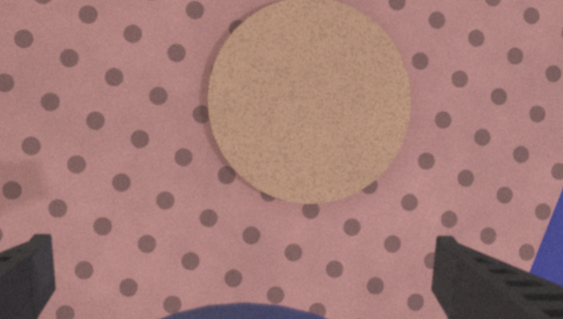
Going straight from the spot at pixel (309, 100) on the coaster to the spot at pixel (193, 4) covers 7.1cm.
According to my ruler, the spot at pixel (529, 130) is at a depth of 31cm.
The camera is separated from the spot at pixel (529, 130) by 31cm.
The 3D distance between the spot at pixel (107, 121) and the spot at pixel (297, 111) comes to 9cm.
